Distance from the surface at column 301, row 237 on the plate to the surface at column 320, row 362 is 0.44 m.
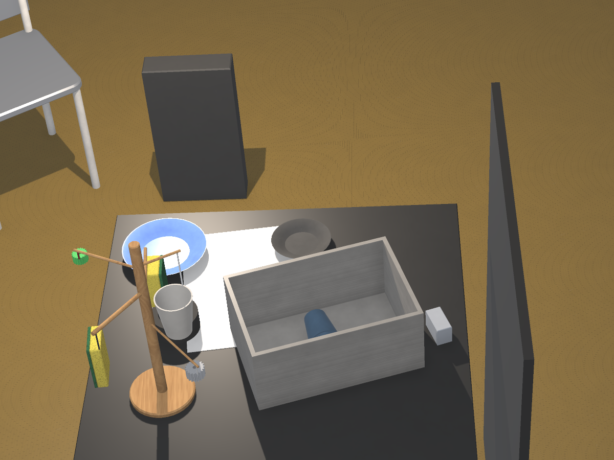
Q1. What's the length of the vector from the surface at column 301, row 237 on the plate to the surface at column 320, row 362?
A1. It comes to 0.44 m.

